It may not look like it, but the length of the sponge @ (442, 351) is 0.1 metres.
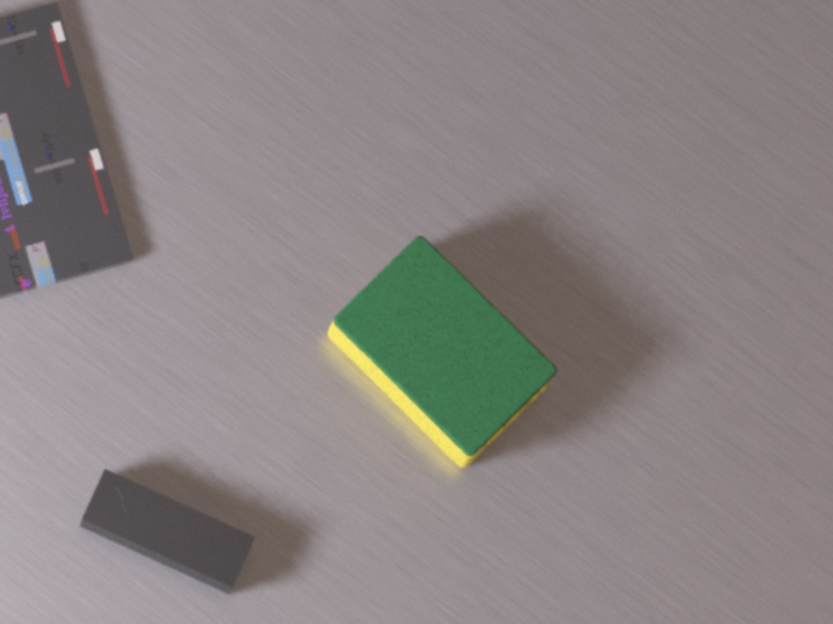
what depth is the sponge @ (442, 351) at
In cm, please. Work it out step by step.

Physical size = 10.0 cm (your figure)
Edge pixels: (371, 280), (512, 421)
Size in the image = sqrt((512 - 371)^2 + (421 - 280)^2) = 199 px
Focal length: about 5550 px
Distance = focal length * physical size / size in the image = 5550 * 10.0 / 199 = 278.9 cm
